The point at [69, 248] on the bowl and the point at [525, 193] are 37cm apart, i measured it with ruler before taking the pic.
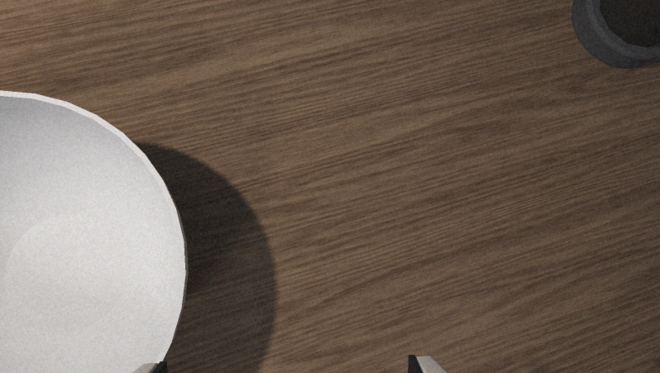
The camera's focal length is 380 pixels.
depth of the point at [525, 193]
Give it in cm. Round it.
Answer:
The depth is 33cm.
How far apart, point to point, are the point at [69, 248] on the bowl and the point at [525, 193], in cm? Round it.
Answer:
37cm
